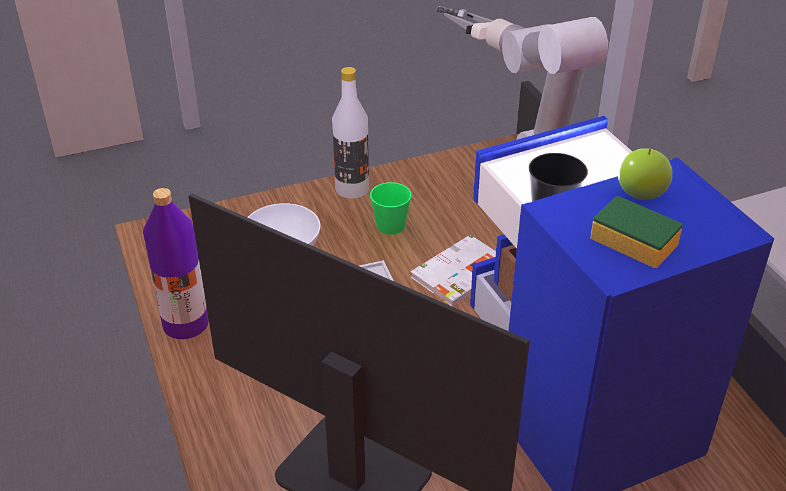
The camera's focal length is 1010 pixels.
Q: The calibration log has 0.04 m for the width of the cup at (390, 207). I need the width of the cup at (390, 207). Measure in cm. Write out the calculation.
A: Actual size = 4.0 cm (from the question)
Answer: 4.0 cm
